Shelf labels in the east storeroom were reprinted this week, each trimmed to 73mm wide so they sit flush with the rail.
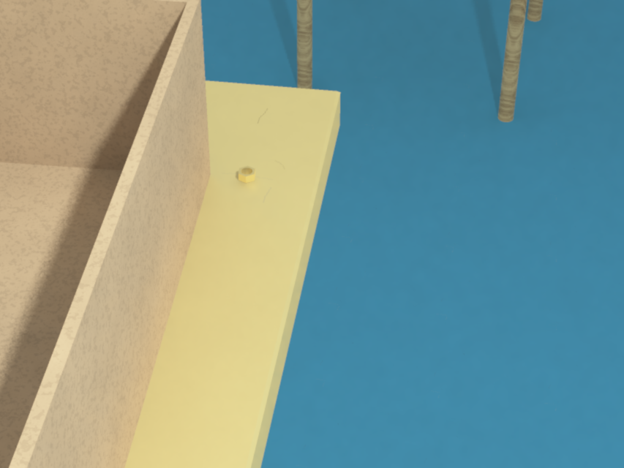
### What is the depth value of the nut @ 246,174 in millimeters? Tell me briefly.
Maybe 796mm.

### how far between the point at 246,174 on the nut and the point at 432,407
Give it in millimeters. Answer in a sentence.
It comes to 1093mm.

